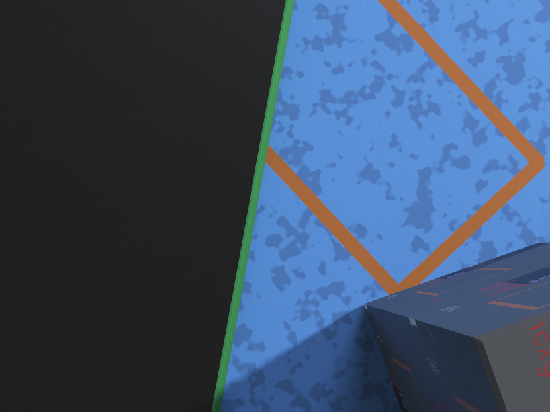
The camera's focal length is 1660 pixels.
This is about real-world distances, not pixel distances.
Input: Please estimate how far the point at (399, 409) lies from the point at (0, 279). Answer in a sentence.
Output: In the real scene, the point at (399, 409) and the point at (0, 279) are separated by 0.097 m, point to point.
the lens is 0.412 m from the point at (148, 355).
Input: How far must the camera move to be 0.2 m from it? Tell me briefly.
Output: Going by the figure you gave, it's 0.212 m.
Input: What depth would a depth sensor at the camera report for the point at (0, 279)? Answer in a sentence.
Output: The camera sees the point at (0, 279) at a depth of 0.412 m.
